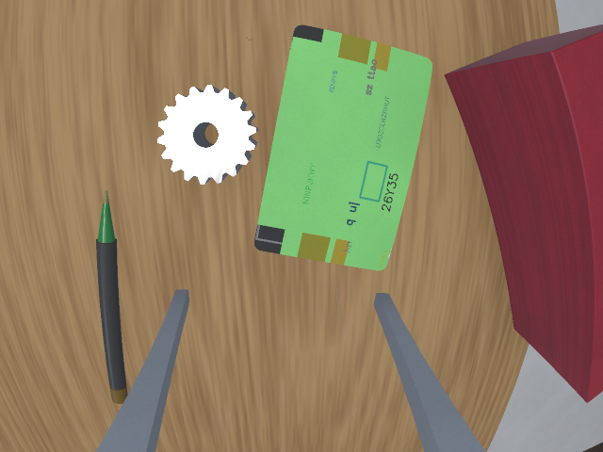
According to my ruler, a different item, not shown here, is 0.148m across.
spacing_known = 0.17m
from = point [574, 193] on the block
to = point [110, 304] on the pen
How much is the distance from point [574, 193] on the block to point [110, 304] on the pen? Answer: 0.17m.
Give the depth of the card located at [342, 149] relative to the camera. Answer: Approximately 0.133m.
